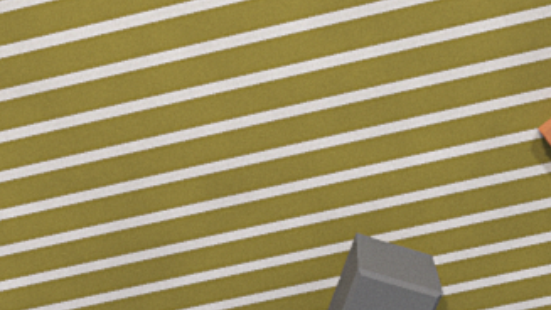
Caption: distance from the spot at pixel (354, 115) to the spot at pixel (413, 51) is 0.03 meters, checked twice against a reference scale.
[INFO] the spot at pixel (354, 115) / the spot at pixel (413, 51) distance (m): 0.03
